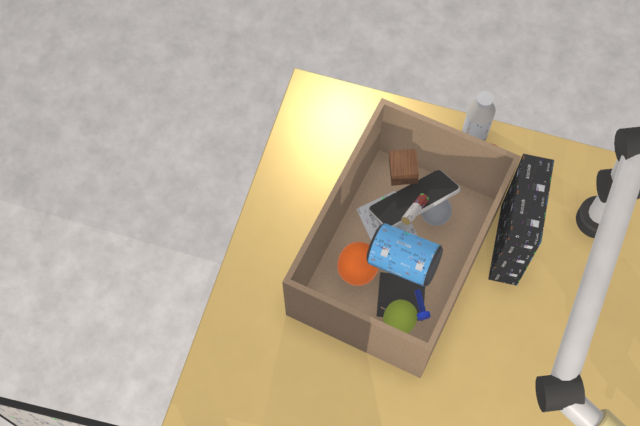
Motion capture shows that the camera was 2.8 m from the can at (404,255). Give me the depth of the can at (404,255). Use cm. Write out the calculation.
Depth ≈ 280.0 cm (from the question)
No estimate is needed, so the answer is 280.0 cm.
